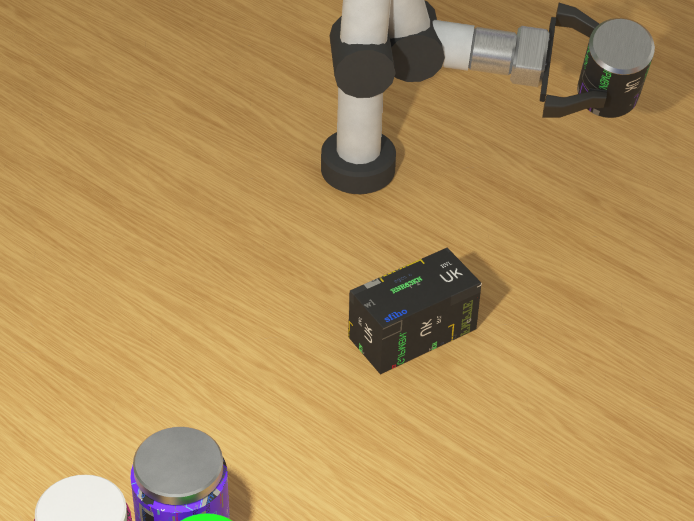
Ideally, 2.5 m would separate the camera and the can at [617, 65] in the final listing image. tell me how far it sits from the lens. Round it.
1.8 m

